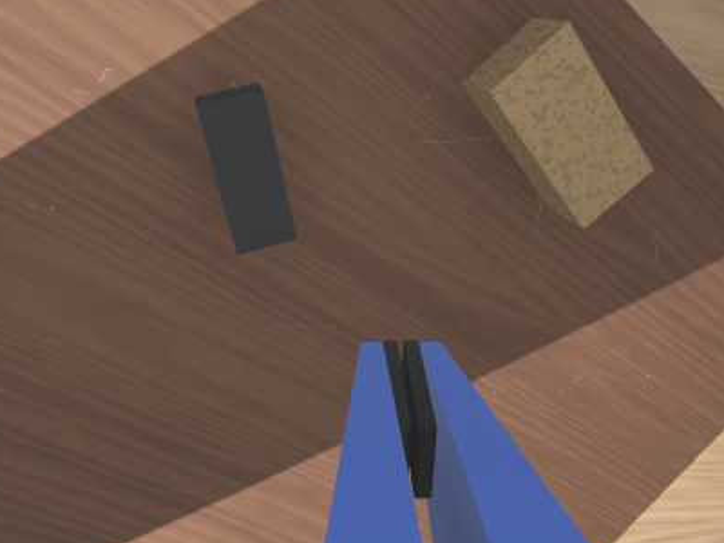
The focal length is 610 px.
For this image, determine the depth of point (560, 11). Roughly 205 mm
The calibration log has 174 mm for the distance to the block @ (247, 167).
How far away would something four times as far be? 696 mm
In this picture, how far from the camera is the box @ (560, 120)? Roughly 188 mm
